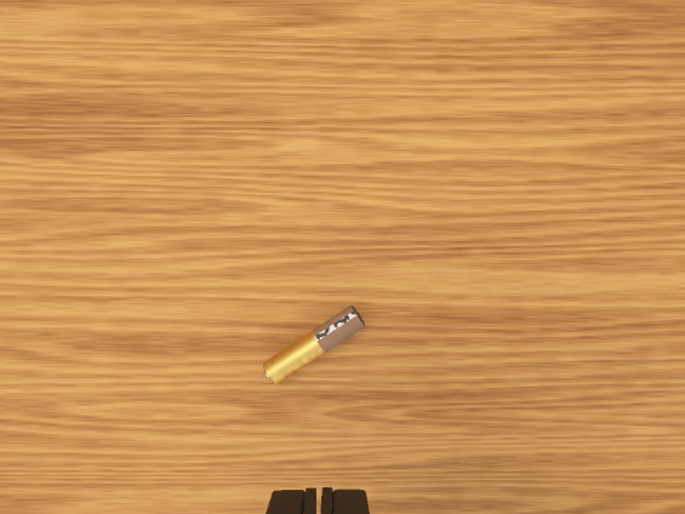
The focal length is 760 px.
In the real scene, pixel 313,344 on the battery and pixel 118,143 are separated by 11.3 centimeters, point to point.
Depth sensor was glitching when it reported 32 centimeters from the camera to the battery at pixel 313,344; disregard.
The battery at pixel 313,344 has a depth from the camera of 30.4 centimeters.
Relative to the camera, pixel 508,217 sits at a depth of 30.8 centimeters.
